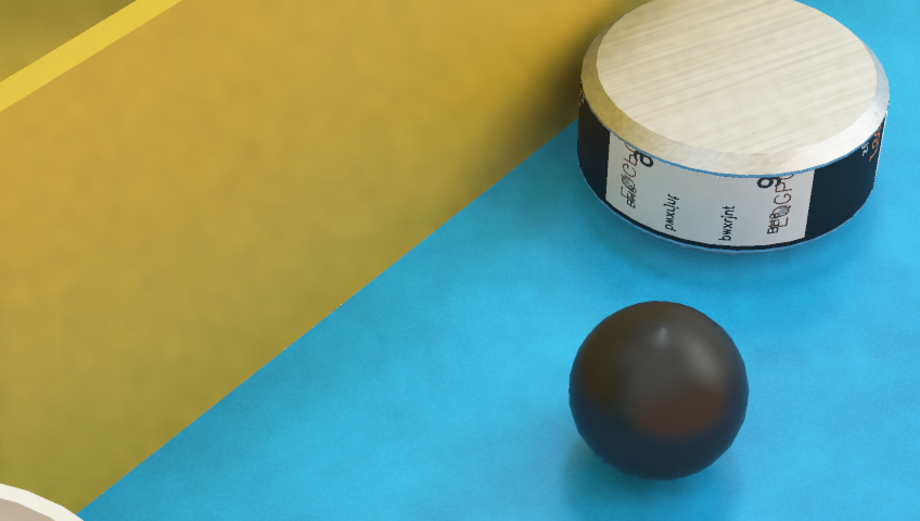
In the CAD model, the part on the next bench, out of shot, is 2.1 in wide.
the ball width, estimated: 1.7 in.
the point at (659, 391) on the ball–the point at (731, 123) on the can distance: 4.2 in.
